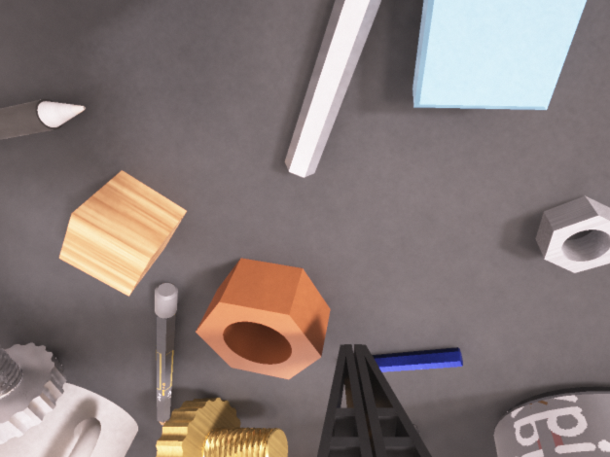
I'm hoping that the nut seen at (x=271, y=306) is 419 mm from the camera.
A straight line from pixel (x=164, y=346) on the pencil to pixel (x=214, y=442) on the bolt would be 59 mm long.
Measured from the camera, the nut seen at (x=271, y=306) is 112 mm away.
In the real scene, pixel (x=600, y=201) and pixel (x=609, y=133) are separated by 18 mm, point to point.
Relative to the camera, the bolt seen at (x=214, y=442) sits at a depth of 181 mm.
